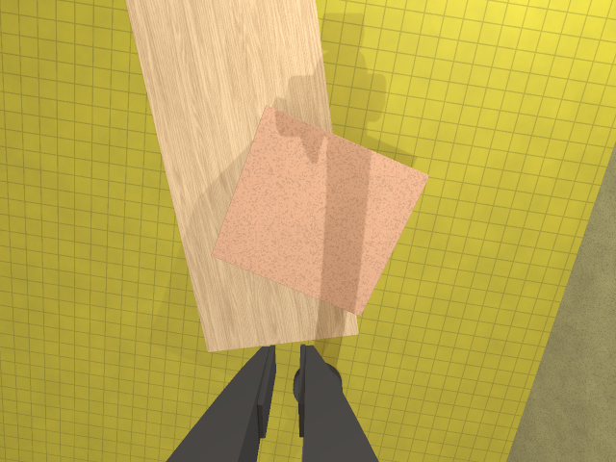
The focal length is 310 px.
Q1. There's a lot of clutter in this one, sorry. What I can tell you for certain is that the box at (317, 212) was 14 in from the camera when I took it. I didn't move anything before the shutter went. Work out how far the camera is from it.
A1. In camera coordinates, the box at (317, 212) has a depth of 14 in.

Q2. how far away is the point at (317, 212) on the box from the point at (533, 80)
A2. A straight line from the point at (317, 212) on the box to the point at (533, 80) would be 12.8 in long.

